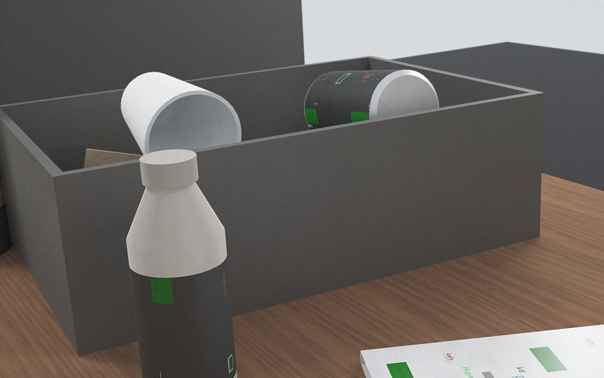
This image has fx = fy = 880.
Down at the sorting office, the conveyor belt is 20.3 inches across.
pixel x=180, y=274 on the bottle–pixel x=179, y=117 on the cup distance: 12 inches
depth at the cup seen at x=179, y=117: 29.1 inches
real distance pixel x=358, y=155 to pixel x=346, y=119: 4.1 inches
